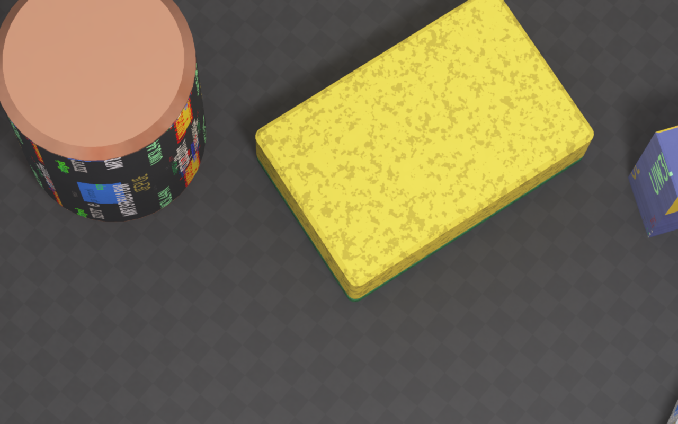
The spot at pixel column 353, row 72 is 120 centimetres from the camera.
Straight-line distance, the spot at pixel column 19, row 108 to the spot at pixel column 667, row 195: 33.1 centimetres.
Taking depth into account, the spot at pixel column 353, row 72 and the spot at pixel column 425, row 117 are 4.5 centimetres apart.
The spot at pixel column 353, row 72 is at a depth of 120 centimetres.
